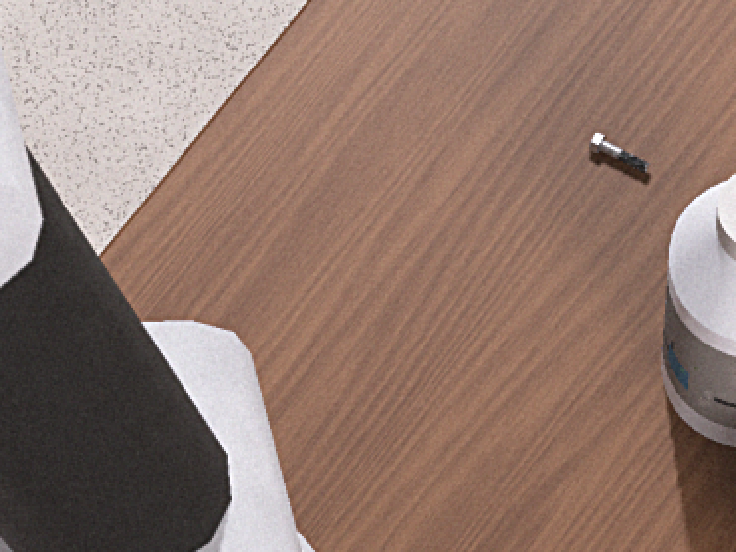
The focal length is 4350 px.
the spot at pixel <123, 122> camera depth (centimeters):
224
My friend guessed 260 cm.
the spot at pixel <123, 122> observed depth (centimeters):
224
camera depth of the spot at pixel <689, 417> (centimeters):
142
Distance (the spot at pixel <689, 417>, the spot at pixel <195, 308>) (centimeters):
17
